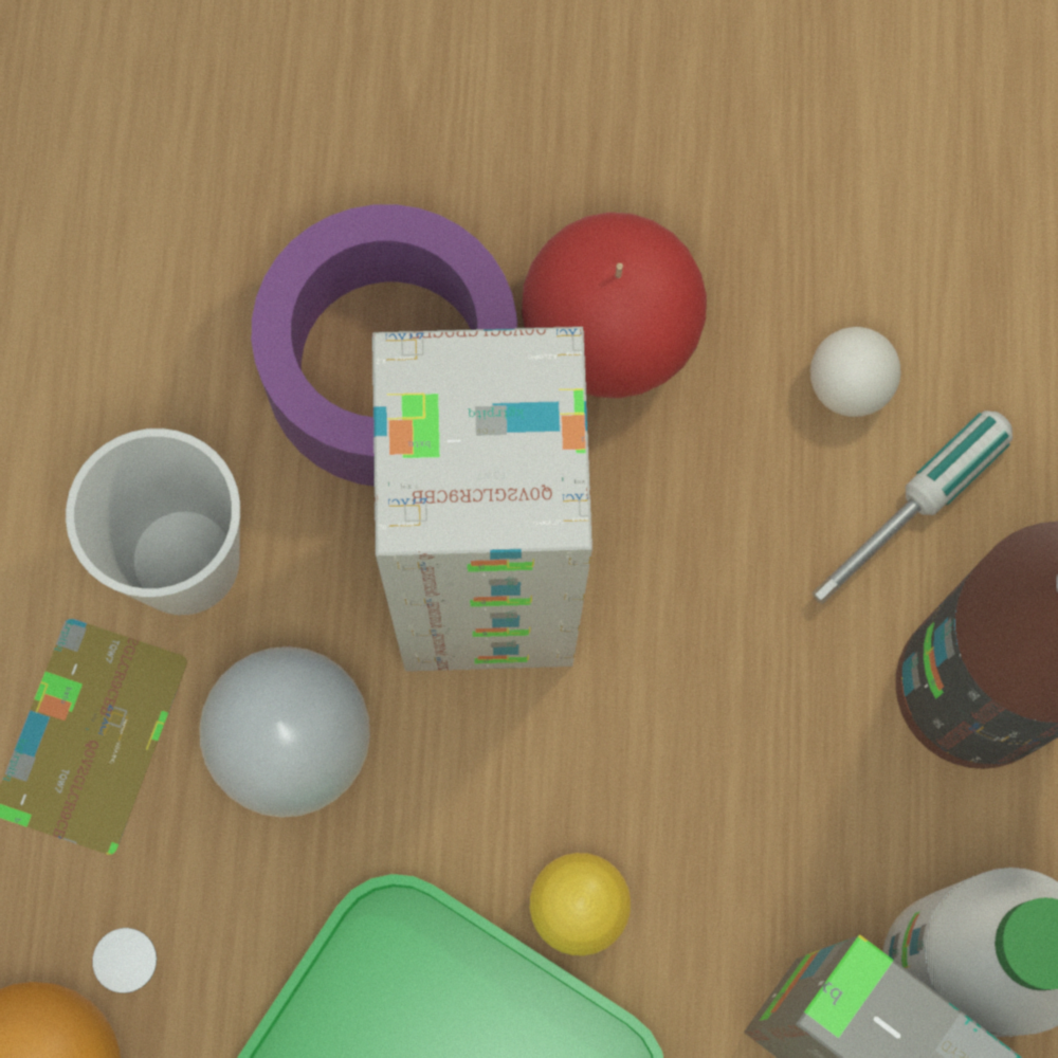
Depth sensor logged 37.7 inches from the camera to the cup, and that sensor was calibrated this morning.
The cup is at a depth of 37.7 inches.
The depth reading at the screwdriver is 37.4 inches.
